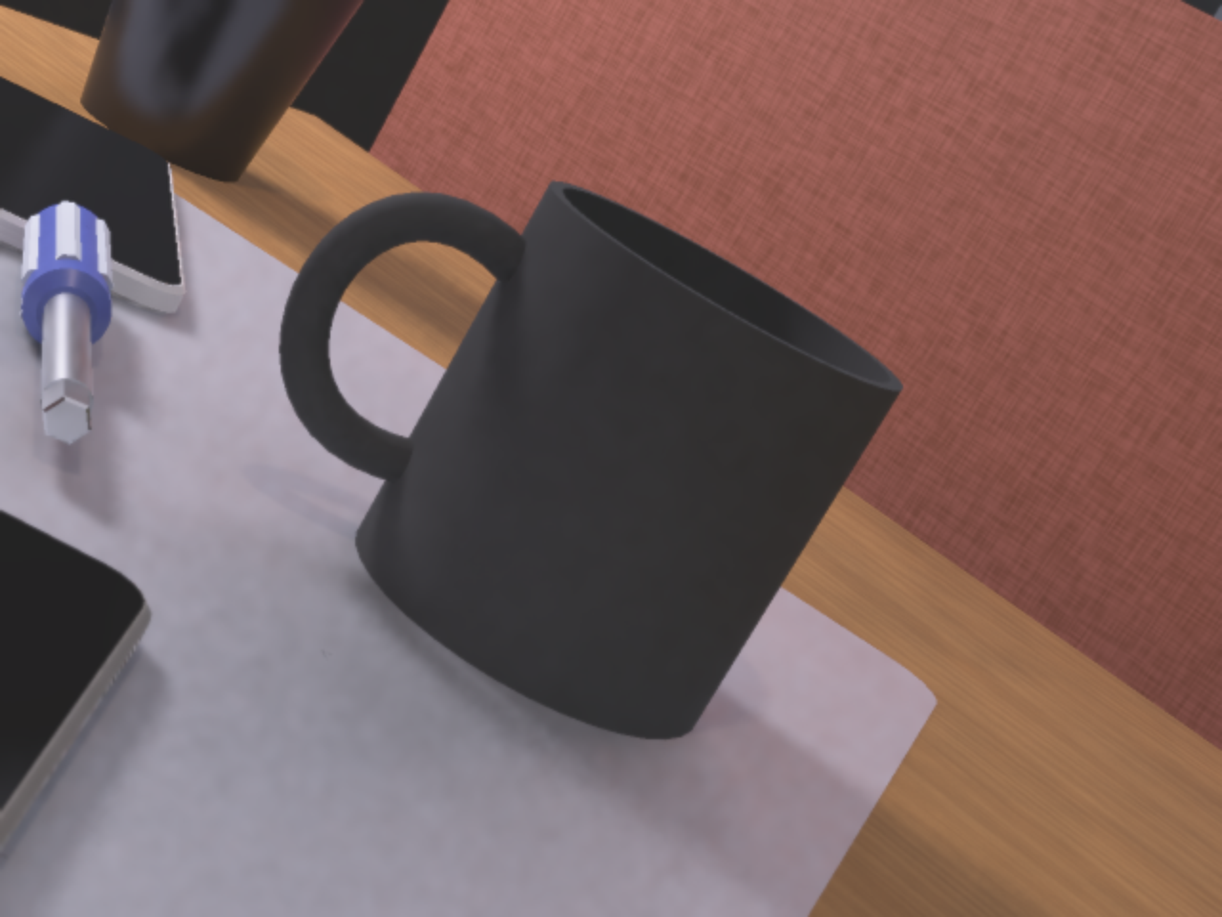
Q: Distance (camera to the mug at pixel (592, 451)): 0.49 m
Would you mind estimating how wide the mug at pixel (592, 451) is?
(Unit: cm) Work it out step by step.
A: Depth ≈ 49.0 cm, as given
Opposite edges: (298, 276), (785, 577)
Size in the image = √((785 - 298)² + (577 - 276)²) = 573 px
Focal length ≈ 1920 px
Actual size = depth × size in the image / focal length = 49.0 × 573 / 1920 = 14.6 cm
